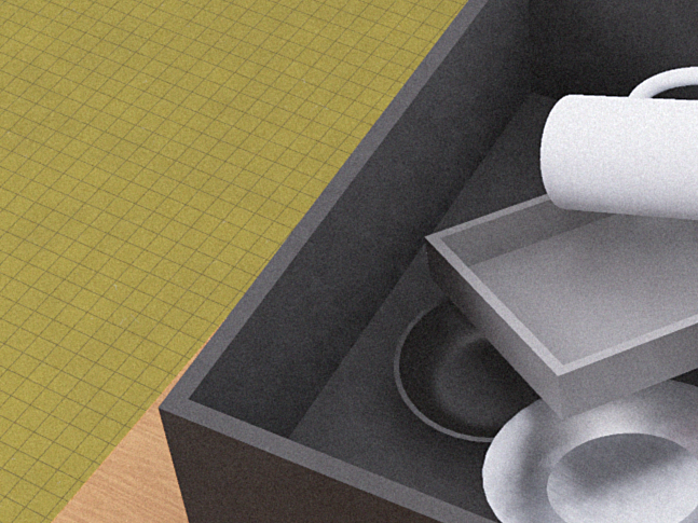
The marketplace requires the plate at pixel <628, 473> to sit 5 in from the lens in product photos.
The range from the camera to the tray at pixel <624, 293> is 43 in.
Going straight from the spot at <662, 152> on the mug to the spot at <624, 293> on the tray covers 3 in.
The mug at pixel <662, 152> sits 42 in from the camera.
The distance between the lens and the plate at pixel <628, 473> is 40 in.
